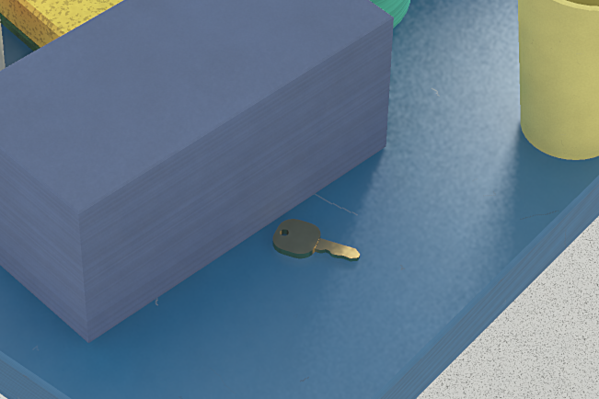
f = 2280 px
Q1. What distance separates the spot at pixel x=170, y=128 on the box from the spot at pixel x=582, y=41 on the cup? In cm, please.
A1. 18.6 cm

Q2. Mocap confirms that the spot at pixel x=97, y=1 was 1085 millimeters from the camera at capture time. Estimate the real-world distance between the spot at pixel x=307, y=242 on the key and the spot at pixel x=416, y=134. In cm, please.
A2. 8.9 cm

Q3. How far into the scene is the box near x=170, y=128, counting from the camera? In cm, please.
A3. 95.1 cm

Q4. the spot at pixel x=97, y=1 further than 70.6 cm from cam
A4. yes

